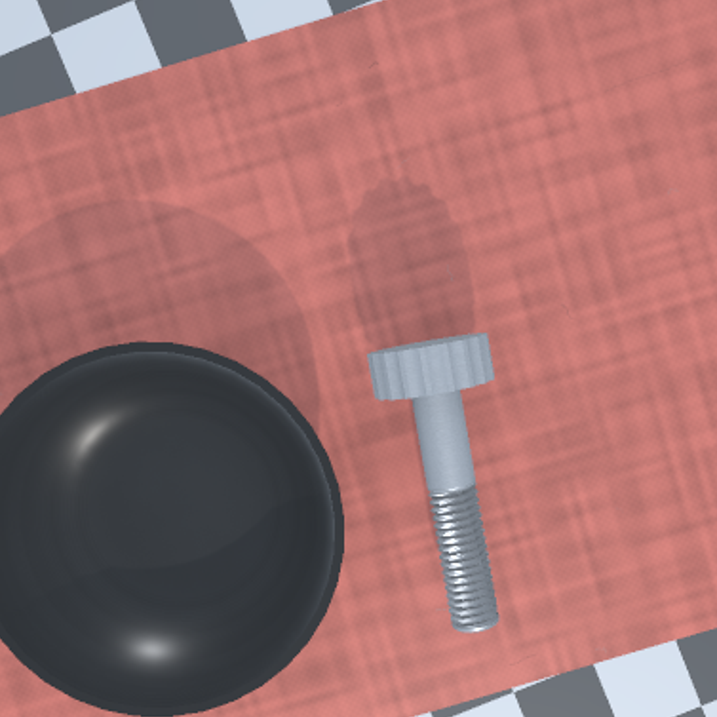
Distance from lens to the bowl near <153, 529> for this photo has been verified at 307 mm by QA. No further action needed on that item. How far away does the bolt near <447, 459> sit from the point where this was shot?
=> 273 mm
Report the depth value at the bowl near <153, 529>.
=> 307 mm
